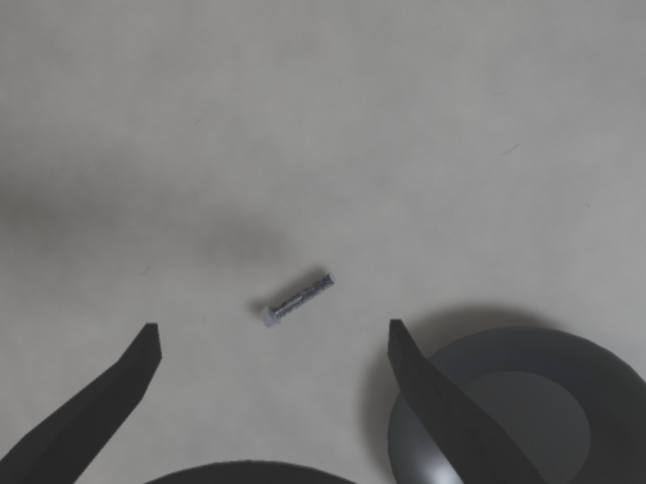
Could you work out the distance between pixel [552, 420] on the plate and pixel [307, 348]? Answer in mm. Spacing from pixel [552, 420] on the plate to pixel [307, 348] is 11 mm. 11 mm can't be right. It looks like about 149 mm.
